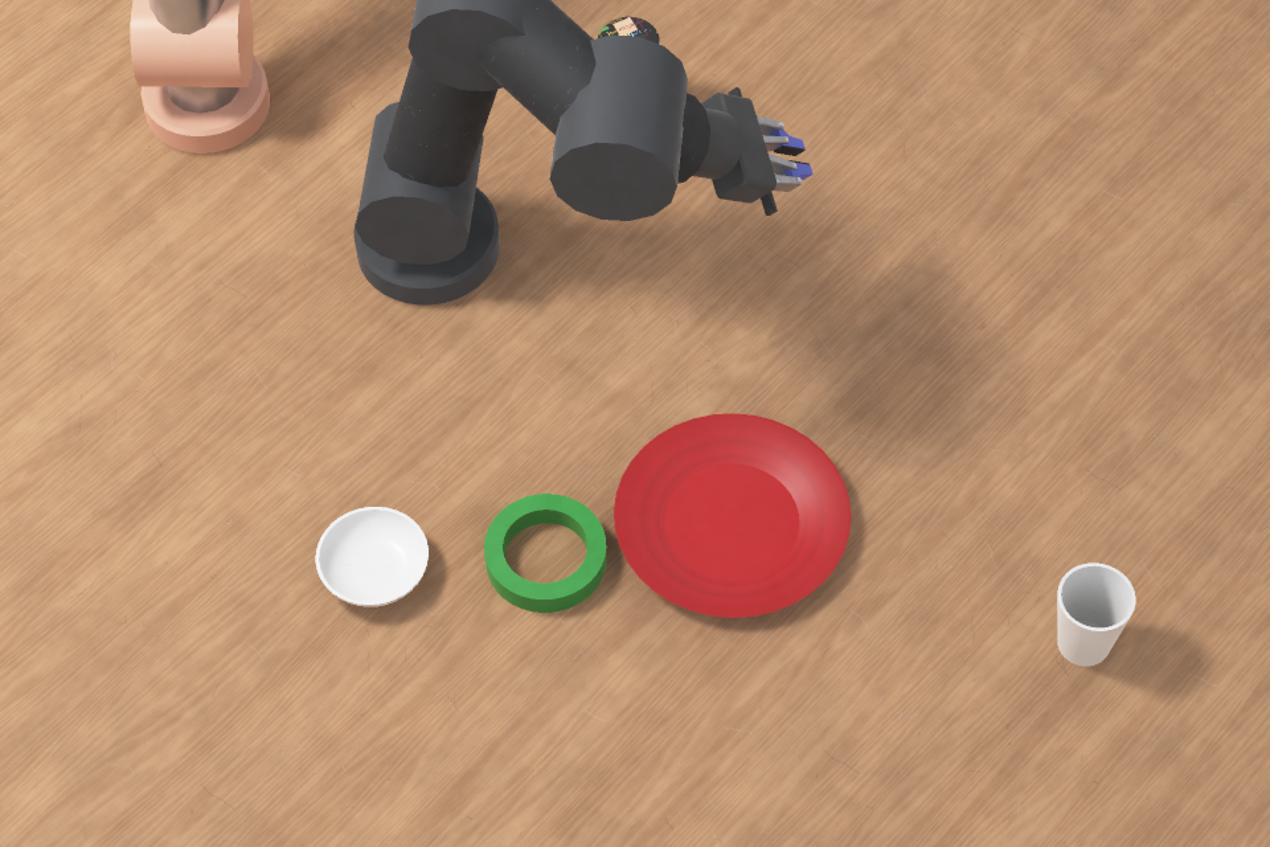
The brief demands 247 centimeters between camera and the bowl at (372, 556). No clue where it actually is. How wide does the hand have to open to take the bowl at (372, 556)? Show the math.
Depth ≈ 240.9 cm
Edges: (316, 557), (427, 557)
Apparent span = 427 − 316 = 111 px
Focal length ≈ 2680 px
Physical span = depth × apparent span / focal length = 240.9 × 111 / 2680 = 10.0 cm
